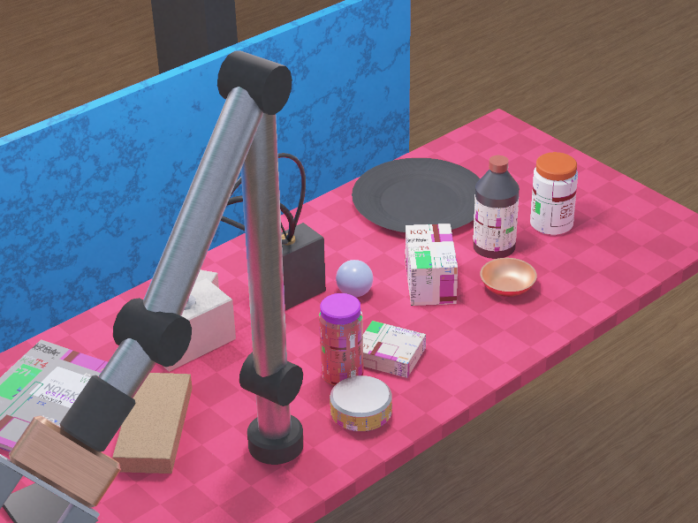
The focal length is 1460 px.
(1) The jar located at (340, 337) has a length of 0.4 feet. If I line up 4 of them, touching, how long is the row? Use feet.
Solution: 1.6 feet
